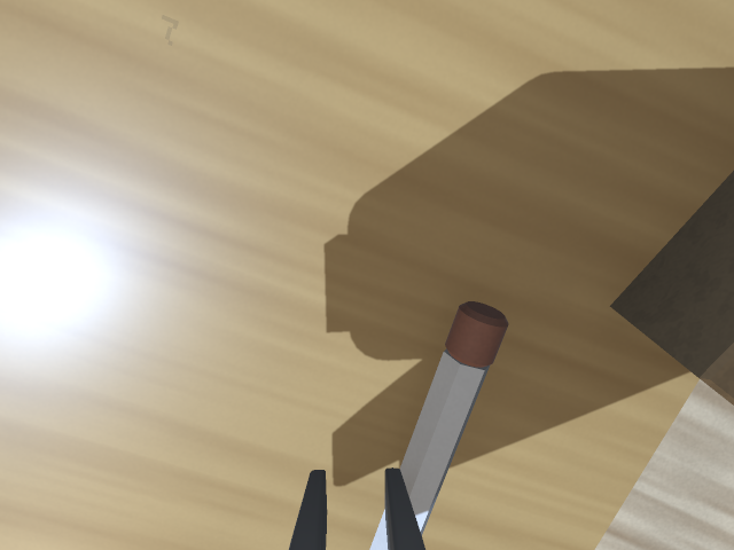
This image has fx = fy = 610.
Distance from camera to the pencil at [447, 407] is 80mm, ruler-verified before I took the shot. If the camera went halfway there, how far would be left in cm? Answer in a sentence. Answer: That would be 4 centimetres.
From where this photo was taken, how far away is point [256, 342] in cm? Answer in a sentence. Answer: The scene depth at point [256, 342] is 8.2 centimetres.
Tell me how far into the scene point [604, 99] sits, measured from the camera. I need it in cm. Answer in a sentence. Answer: The camera is separated from point [604, 99] by 7.5 centimetres.
